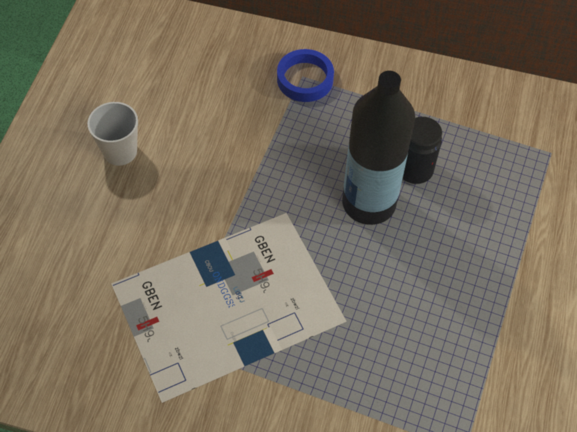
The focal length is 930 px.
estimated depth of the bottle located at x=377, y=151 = 1.31 m.
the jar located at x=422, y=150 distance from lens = 1.44 m.
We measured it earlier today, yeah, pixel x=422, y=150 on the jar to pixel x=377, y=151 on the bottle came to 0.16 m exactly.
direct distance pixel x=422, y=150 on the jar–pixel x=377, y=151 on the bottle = 0.16 m.
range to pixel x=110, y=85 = 1.64 m.
